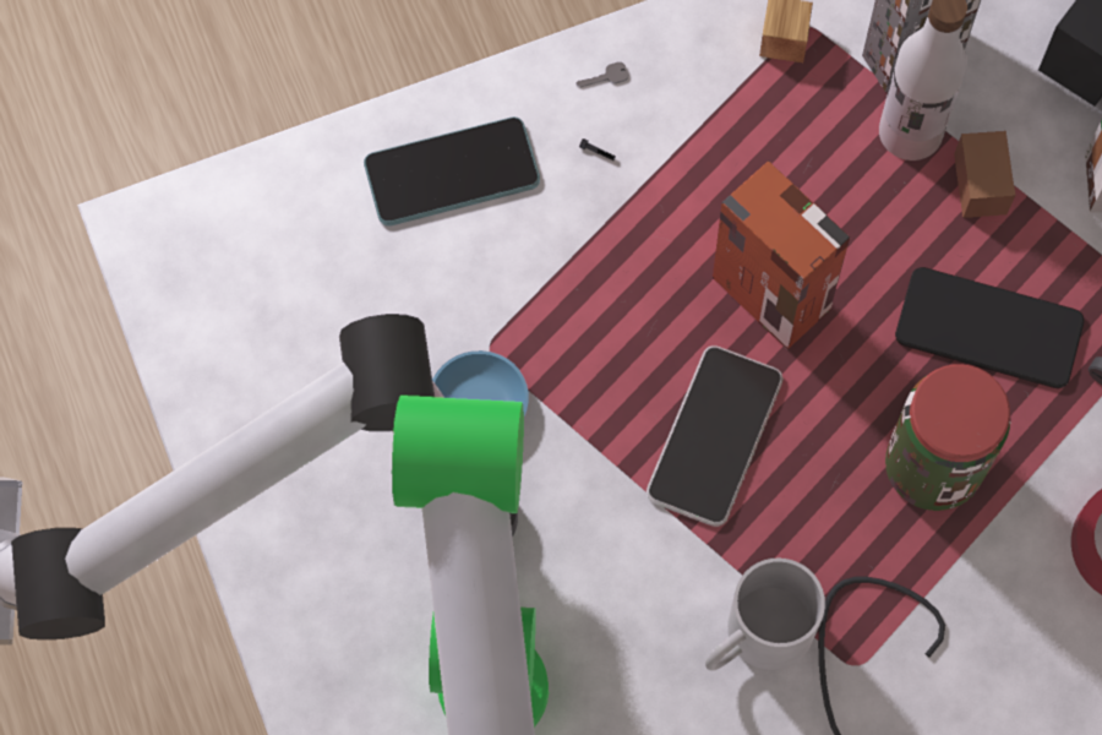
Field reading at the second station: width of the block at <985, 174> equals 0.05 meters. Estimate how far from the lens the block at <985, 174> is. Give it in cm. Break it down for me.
Real span ~ 5.0 cm (from the question)
Endpoints: (958, 177), (1010, 170)
Apparent span = sqrt((1010 - 958)**2 + (177 - 170)**2) = 52 px
Focal length ~ 2110 px
Depth = focal length * real span / apparent span = 2110 * 5.0 / 52 = 202.9 cm
